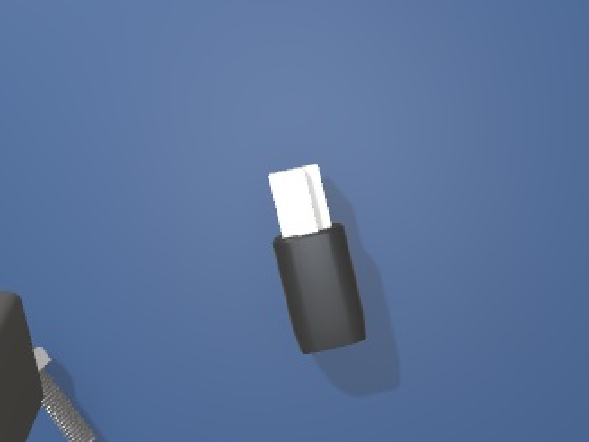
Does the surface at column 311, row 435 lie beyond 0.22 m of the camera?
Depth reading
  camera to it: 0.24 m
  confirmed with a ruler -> Yes
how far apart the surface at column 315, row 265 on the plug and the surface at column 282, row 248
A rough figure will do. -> ~0.01 m
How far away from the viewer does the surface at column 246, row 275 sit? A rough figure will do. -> ~0.24 m
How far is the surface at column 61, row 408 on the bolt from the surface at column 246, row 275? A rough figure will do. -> ~0.06 m
